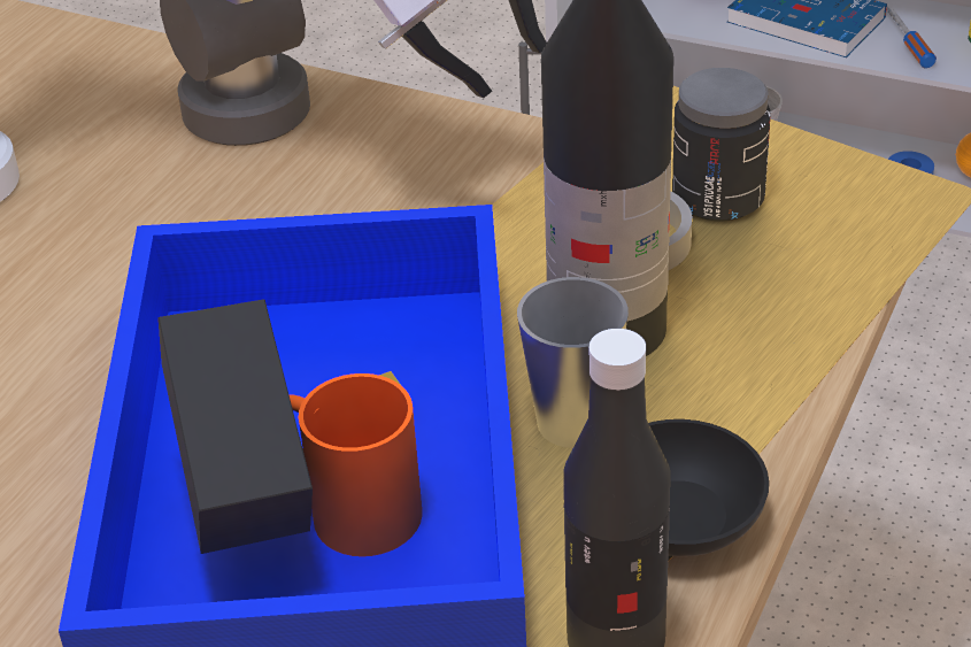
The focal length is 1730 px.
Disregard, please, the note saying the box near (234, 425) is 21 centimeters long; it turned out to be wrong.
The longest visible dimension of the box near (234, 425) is 14.7 centimeters.
